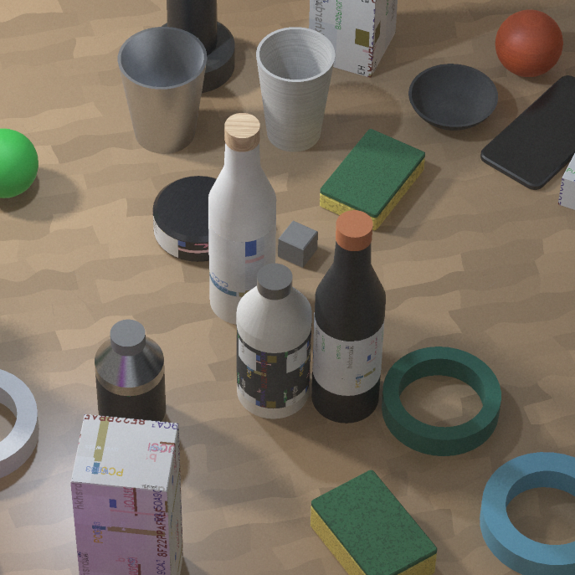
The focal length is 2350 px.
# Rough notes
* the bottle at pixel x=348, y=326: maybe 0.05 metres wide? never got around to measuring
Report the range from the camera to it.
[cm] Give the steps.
Physical size ≈ 5.8 cm
Edges: (315, 315), (384, 318)
Size in the image = √((384 − 315)² + (318 − 315)²) = 69 px
Distance = focal length × physical size ÷ size in the image = 2350 × 5.8 ÷ 69 = 197.5 cm
